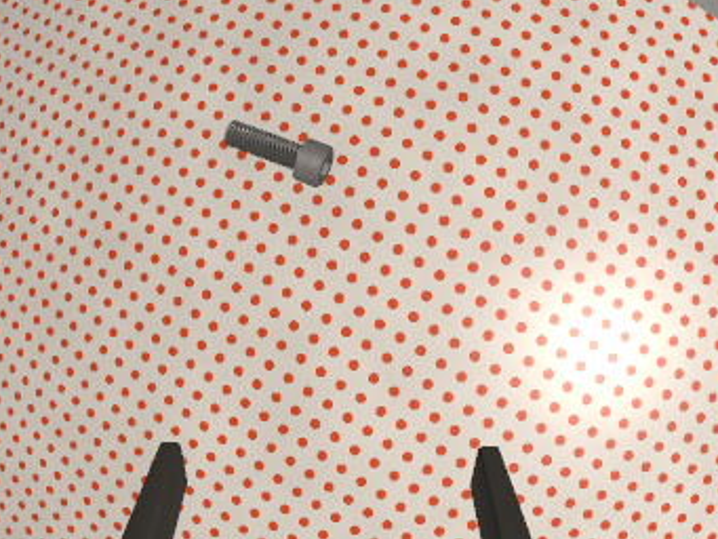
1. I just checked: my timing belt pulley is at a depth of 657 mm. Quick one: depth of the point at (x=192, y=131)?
~369 mm
